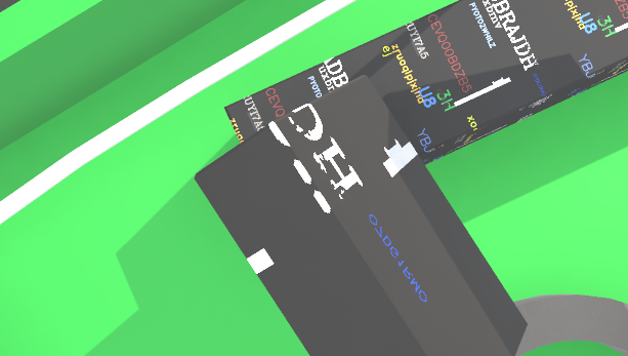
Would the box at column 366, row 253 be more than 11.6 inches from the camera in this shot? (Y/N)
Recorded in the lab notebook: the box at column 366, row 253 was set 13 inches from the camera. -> Y
